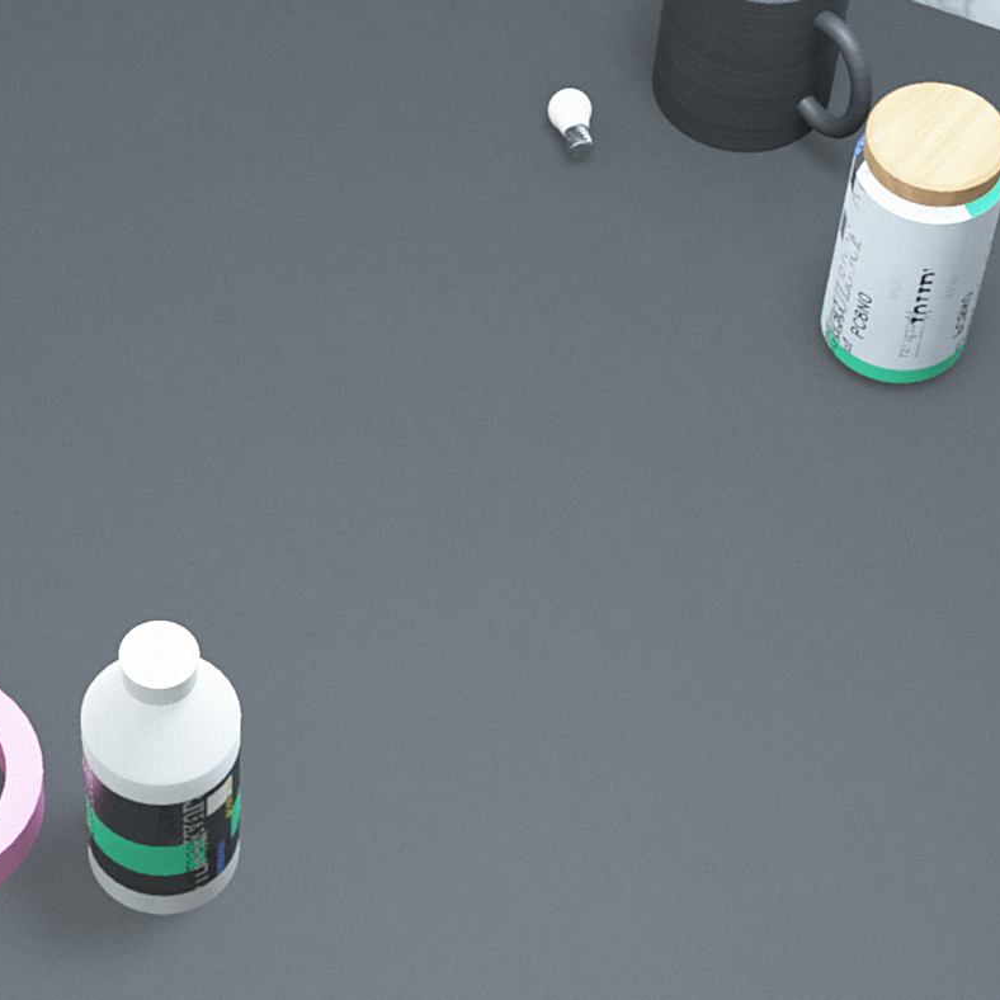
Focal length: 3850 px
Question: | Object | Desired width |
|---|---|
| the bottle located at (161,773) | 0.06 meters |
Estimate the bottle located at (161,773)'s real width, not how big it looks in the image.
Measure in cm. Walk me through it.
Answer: Depth ≈ 150.2 cm
Opposite edges: (84, 768), (239, 768)
Size in pixels = 239 - 84 = 155 px
Physical size = depth · size in pixels / focal length = 150.2 · 155 / 3850 = 6.0 cm
